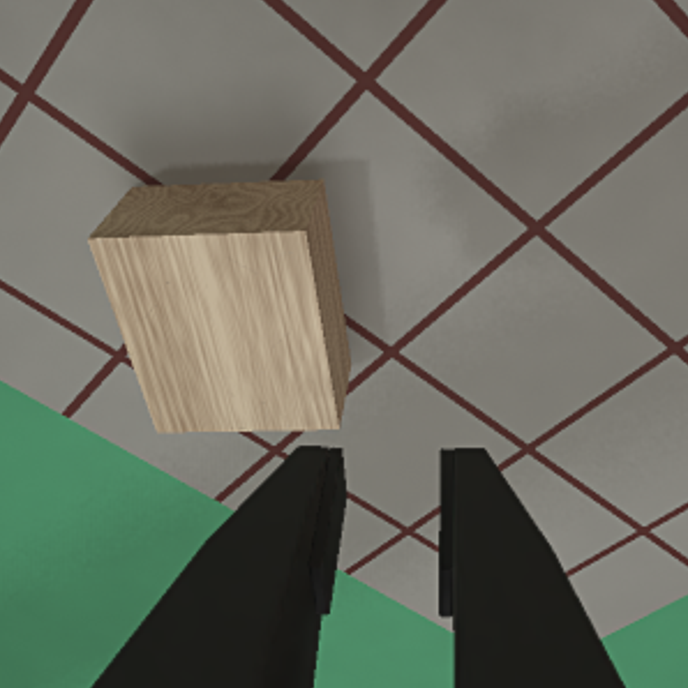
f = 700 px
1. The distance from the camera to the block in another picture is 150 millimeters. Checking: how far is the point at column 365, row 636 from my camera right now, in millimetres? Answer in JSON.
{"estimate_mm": 299}
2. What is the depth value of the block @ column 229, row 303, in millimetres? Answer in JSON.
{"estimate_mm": 167}
